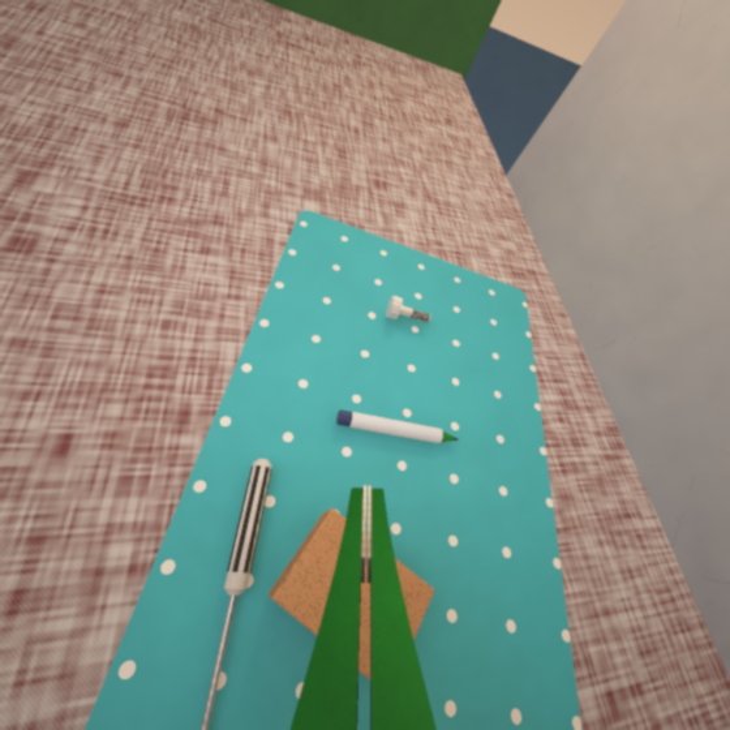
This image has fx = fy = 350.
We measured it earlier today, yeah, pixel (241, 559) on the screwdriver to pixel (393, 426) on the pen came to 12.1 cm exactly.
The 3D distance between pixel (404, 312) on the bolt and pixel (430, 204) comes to 19.4 cm.
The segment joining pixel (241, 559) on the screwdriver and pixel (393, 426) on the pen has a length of 12.1 cm.
